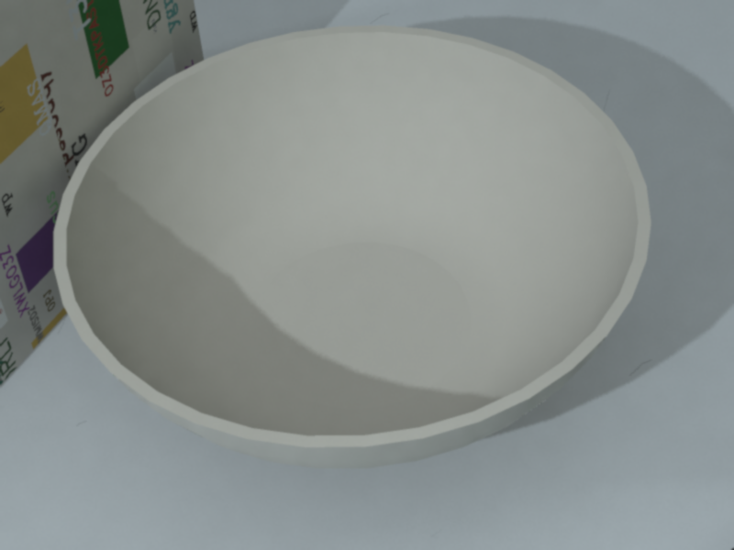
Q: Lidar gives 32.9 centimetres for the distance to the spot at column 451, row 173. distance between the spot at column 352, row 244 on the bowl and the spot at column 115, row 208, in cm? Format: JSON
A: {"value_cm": 5.3}
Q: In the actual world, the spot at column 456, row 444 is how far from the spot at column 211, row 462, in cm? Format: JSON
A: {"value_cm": 5.7}
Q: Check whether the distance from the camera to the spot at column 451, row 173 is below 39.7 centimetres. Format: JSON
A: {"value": true}
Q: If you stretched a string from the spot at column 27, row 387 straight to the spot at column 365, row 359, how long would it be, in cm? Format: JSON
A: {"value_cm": 6.9}
